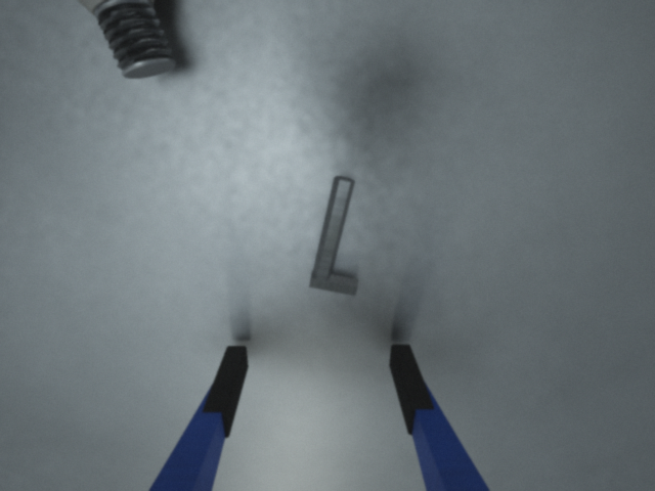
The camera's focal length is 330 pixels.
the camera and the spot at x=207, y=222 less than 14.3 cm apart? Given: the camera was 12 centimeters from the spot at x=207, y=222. yes
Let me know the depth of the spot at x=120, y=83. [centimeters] ~10.3 cm
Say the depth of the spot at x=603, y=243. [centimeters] ~12.6 cm
